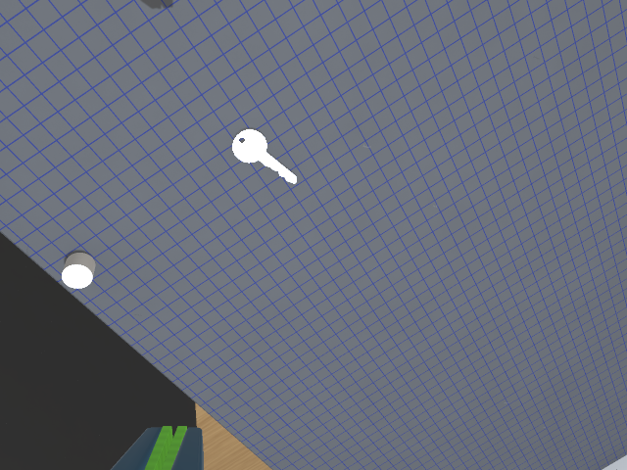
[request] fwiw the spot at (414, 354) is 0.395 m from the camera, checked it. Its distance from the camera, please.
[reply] Using the given value, 0.395 m.
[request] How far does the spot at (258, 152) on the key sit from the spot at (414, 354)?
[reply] It comes to 0.208 m.
